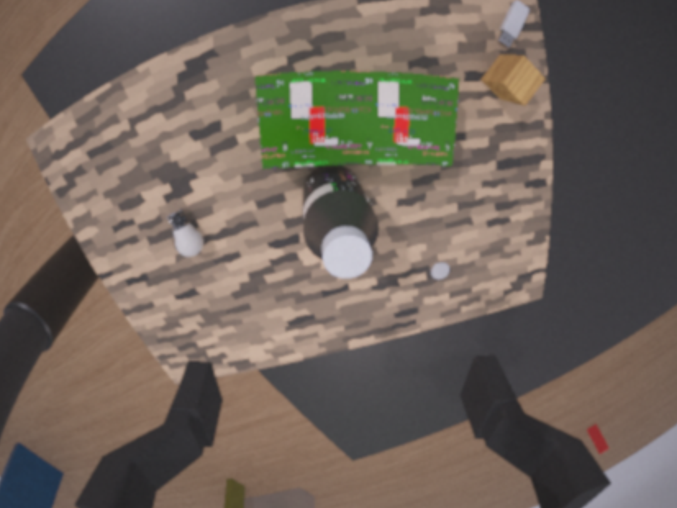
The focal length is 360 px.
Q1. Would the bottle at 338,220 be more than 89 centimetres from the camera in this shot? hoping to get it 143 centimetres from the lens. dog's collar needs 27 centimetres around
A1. Nope

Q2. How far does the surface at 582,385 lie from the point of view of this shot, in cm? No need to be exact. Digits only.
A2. 166

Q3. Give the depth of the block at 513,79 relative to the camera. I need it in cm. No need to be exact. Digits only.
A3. 24

